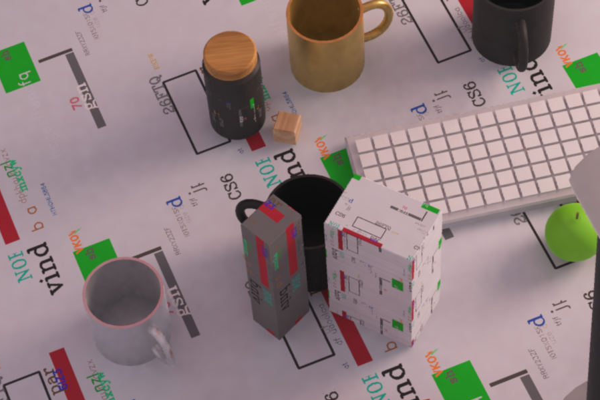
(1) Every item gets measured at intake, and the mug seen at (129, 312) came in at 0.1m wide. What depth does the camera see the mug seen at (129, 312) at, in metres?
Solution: 2.61m
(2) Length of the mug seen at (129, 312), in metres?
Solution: 0.14m
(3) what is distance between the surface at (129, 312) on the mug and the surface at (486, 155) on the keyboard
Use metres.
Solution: 0.51m
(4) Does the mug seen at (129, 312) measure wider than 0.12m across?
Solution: no
